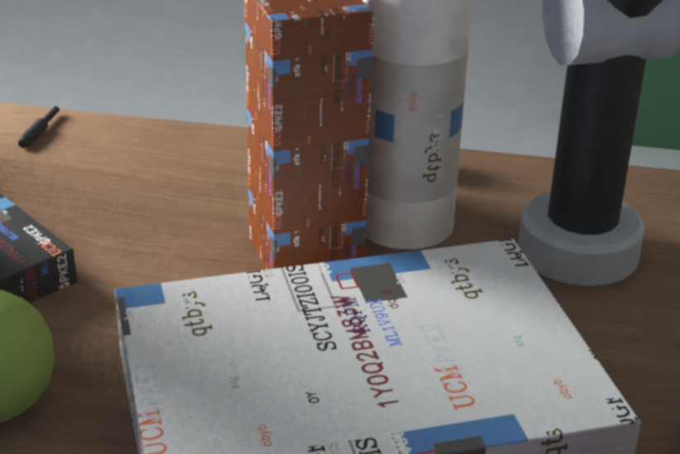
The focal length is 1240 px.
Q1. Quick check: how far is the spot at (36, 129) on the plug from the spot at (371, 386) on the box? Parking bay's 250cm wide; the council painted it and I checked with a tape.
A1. As the crow flies, the spot at (36, 129) on the plug to the spot at (371, 386) on the box is 47.8cm.

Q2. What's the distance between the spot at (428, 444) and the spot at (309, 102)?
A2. The Euclidean distance from the spot at (428, 444) to the spot at (309, 102) measures 25.7cm.

